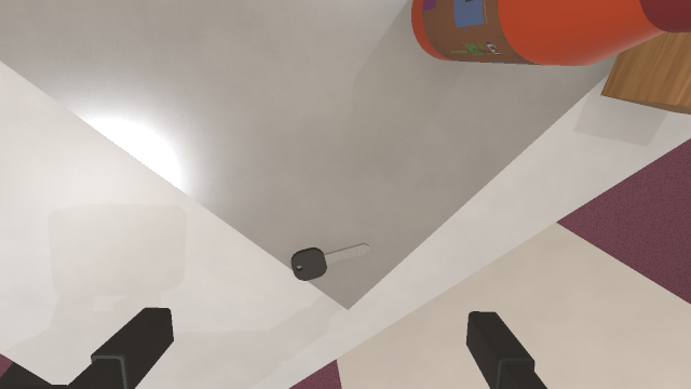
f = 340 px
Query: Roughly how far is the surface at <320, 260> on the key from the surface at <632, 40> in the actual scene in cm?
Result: around 17.5 centimeters
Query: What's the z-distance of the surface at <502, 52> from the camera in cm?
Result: around 12 centimeters
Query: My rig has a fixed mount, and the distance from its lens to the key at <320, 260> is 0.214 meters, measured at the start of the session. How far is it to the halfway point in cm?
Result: 10.7 centimeters
